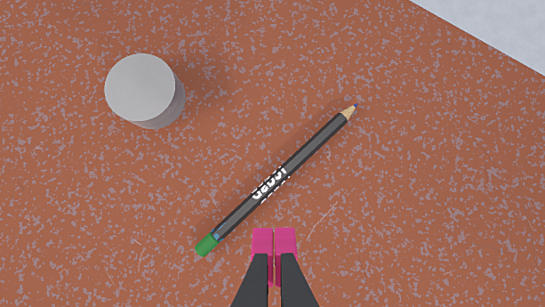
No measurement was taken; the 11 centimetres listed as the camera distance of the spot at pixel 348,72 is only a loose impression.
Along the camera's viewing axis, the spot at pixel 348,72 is 20.5 centimetres out.
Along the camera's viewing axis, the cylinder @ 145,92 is 18.1 centimetres out.
